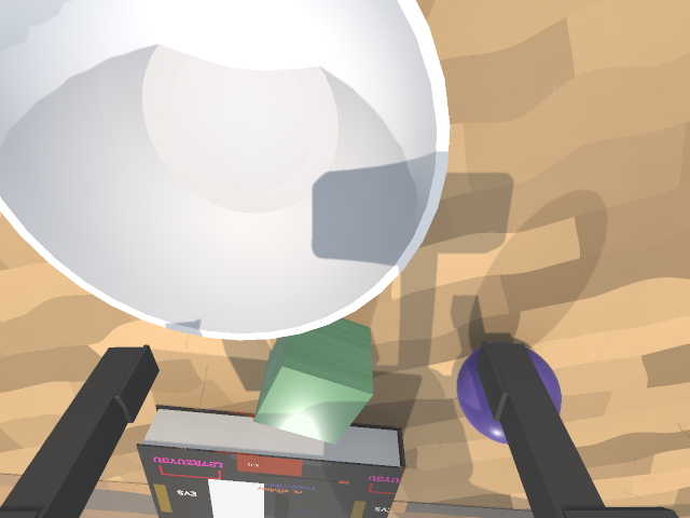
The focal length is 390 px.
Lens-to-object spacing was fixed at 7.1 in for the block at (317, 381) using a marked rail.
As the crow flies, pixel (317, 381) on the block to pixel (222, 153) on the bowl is 4.3 in.
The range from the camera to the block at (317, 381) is 7.1 in.
